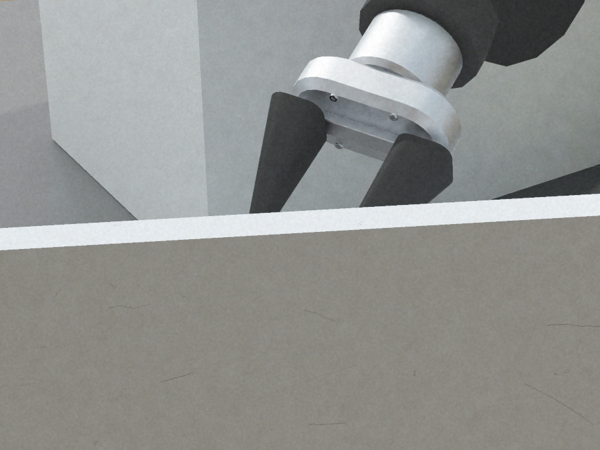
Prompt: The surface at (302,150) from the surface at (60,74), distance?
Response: roughly 48.5 cm

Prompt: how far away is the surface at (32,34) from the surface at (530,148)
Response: ~48.9 cm

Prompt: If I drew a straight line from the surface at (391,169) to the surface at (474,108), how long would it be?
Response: Roughly 38.5 cm in a straight line.

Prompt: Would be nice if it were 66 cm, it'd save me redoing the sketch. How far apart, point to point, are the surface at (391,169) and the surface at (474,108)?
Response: Looks like 38.5 cm.

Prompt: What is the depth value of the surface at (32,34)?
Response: 168.1 cm from the camera.

